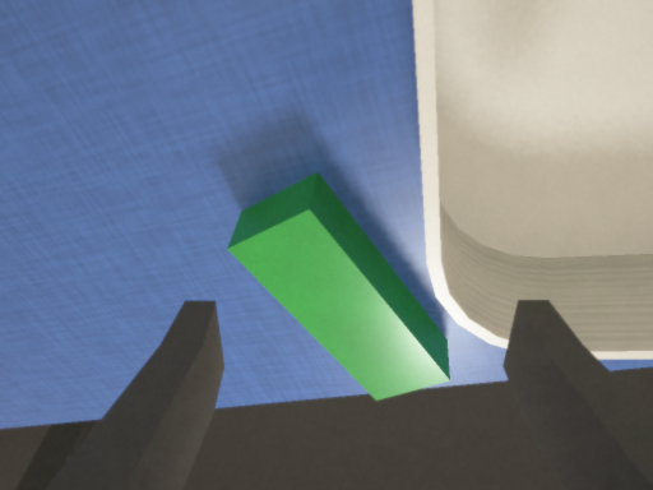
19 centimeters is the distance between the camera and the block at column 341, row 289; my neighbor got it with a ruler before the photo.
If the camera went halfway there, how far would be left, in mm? 95 mm
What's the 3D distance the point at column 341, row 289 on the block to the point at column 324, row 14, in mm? Around 90 mm
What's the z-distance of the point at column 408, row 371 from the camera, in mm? Around 218 mm
